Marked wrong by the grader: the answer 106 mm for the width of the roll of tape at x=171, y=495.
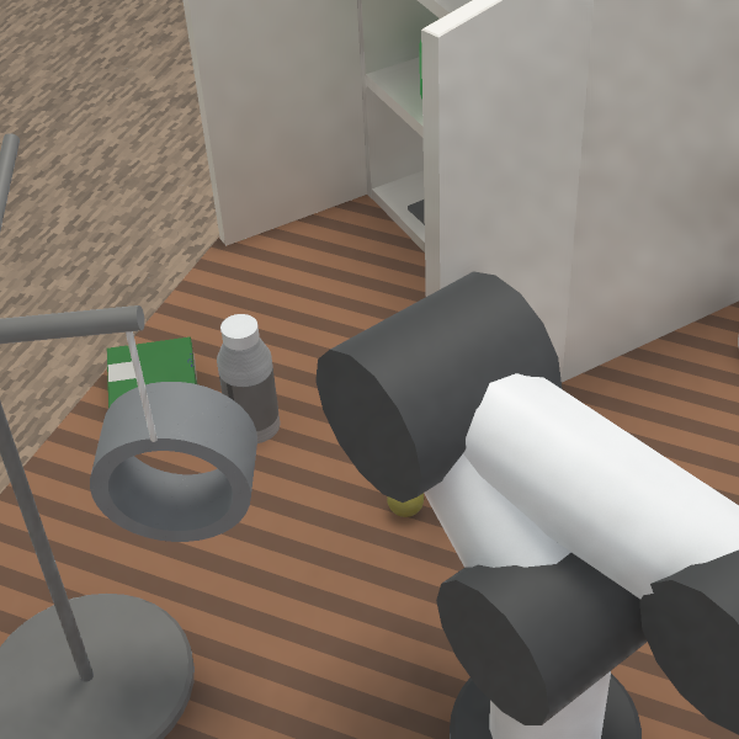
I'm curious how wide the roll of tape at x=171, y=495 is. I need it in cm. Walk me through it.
Depth ≈ 79.3 cm
Edge pixels: (96, 450), (252, 472)
Size in the image = √((252 − 96)² + (472 − 450)²) = 158 px
Focal length ≈ 1300 px
Actual size = depth × size in the image / focal length = 79.3 × 158 / 1300 = 9.6 cm
